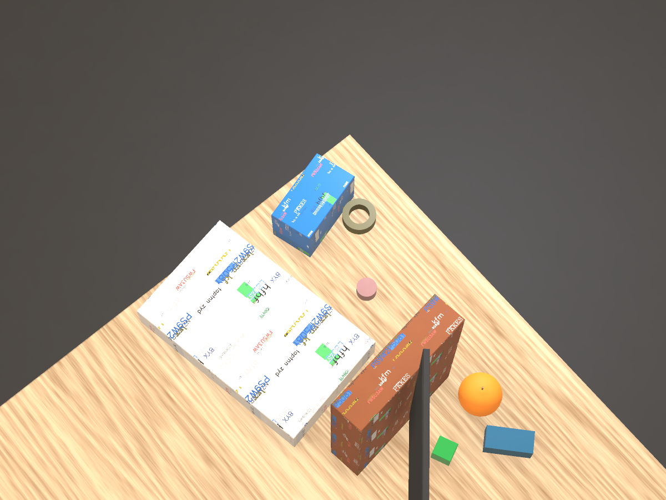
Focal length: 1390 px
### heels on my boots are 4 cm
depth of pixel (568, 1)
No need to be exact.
Roughly 306 cm

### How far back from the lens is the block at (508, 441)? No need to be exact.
Roughly 201 cm

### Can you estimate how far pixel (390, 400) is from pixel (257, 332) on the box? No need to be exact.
Roughly 33 cm

